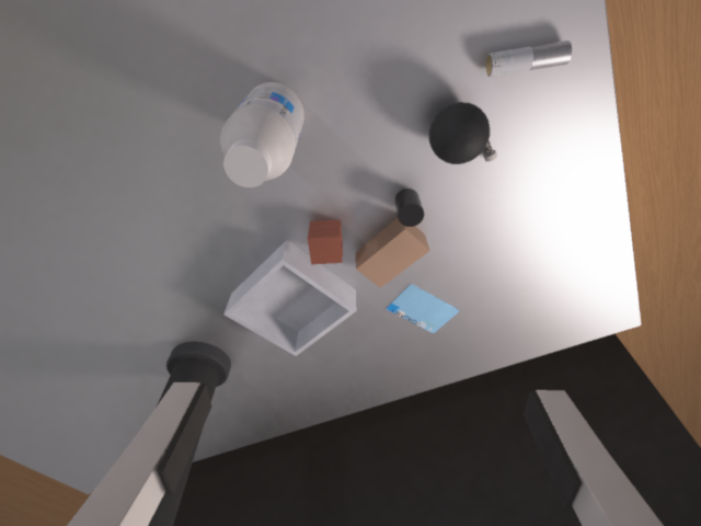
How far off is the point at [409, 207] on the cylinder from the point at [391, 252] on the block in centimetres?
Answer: Around 5.9 cm
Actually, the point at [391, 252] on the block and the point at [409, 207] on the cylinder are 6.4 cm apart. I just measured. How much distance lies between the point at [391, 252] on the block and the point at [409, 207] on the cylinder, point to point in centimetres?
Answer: 6.4 cm
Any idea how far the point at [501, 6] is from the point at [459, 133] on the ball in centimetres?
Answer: Around 11.5 cm
